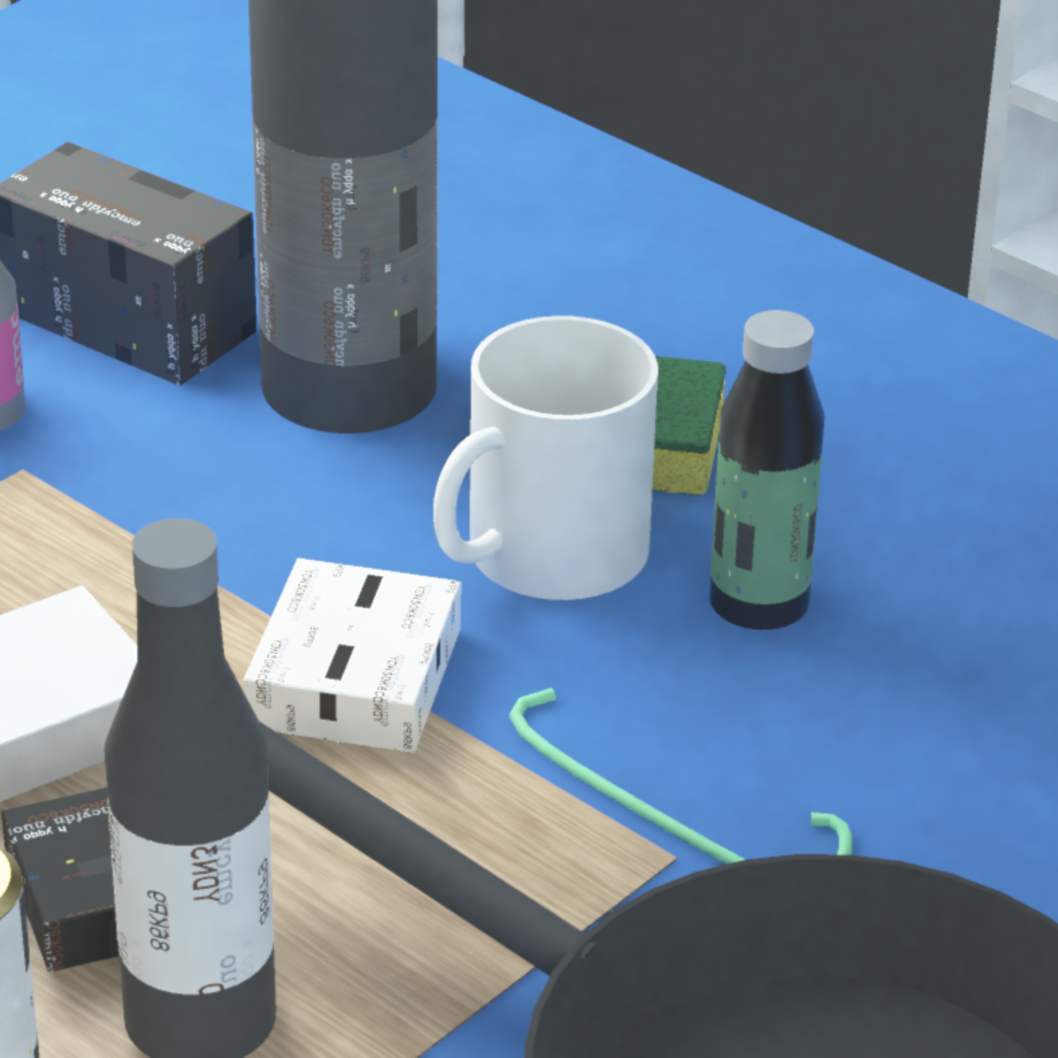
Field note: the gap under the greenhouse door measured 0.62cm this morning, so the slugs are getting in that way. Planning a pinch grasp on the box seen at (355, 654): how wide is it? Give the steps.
Distance from the camera ≈ 148.0 cm
Opposite edges: (260, 640), (445, 668)
Size in pixels = √((445 - 260)² + (668 - 640)²) = 187 px
Focal length ≈ 3390 px
Actual size = distance from the camera × size in pixels / focal length = 148.0 × 187 / 3390 = 8.2 cm
